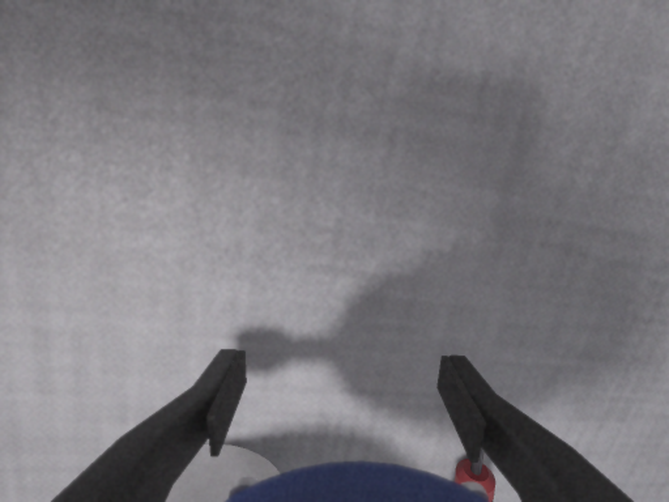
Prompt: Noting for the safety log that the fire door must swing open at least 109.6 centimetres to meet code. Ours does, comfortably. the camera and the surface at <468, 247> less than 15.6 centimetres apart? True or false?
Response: True

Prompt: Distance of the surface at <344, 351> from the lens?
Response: Roughly 12.6 centimetres

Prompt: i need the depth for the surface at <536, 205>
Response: Roughly 12 centimetres

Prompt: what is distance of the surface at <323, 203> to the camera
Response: Roughly 10.9 centimetres

